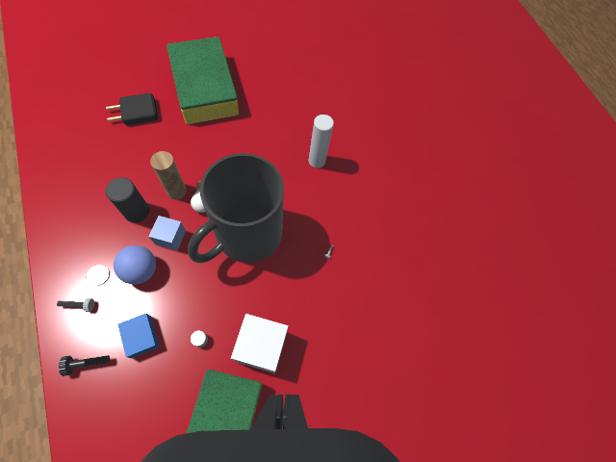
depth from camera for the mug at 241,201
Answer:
Around 47.2 centimeters.
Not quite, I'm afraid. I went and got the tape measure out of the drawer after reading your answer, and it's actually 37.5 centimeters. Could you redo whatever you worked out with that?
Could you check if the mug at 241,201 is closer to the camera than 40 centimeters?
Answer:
yes
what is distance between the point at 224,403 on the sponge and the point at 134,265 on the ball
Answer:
13.4 centimeters
